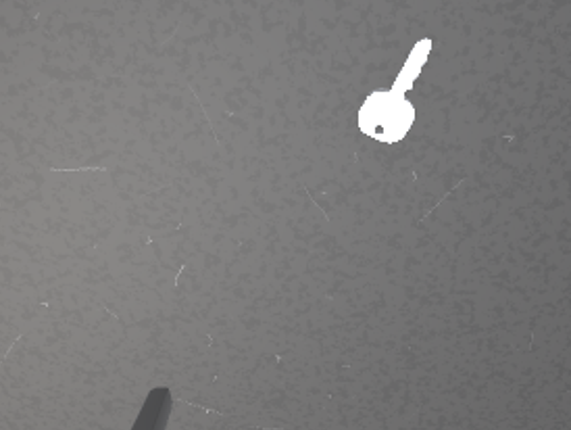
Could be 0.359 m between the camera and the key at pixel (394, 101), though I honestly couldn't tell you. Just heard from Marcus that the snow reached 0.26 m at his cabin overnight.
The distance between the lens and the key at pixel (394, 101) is 0.265 m.
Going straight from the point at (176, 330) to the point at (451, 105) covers 0.17 m.
